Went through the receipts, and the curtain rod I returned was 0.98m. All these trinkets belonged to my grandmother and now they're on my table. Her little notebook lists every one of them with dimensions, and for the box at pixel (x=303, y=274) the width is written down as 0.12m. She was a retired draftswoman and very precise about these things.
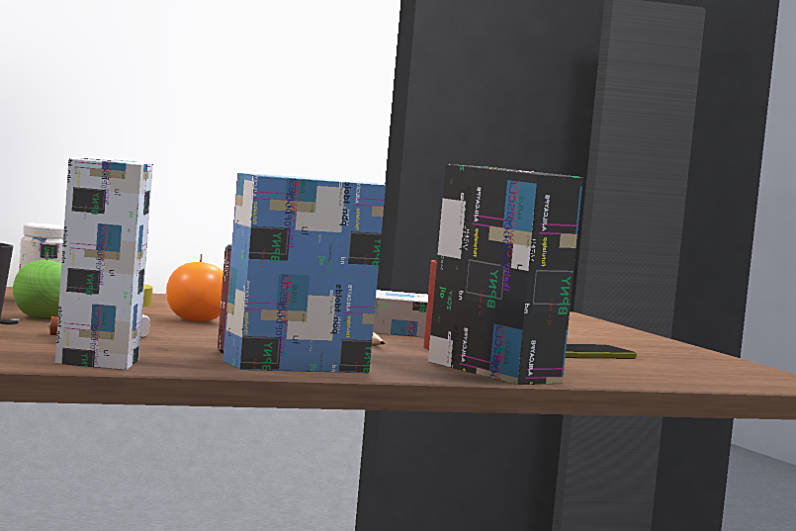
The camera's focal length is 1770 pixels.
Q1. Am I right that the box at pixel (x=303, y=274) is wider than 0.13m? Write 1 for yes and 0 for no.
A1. 0

